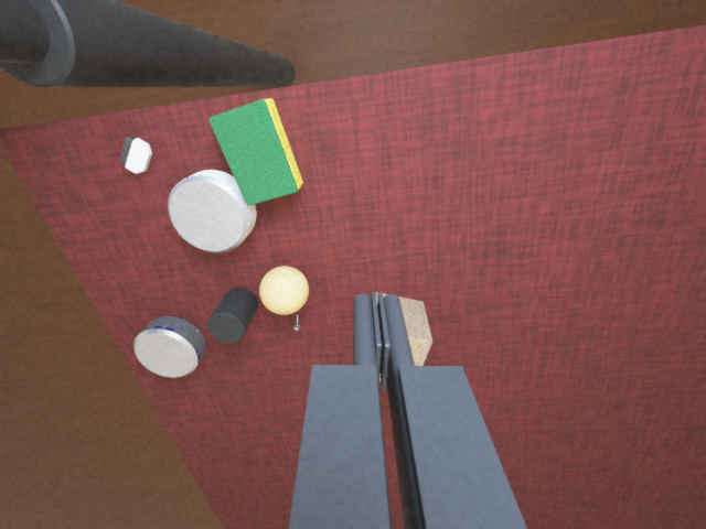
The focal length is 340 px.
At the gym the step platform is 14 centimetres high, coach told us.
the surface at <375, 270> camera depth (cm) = 40.8
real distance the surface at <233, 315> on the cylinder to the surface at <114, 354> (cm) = 187
